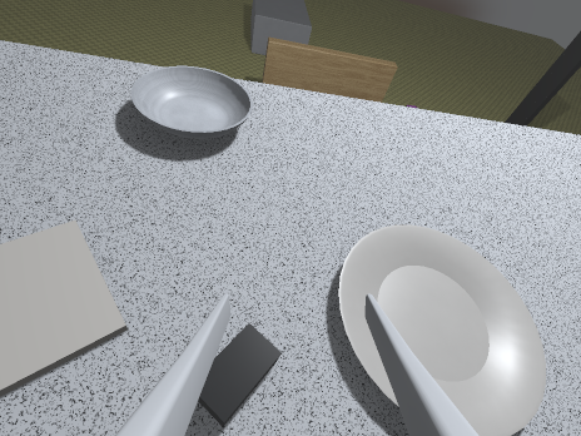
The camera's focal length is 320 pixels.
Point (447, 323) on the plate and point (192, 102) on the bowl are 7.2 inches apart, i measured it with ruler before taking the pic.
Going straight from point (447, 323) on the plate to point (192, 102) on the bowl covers 7.2 inches.
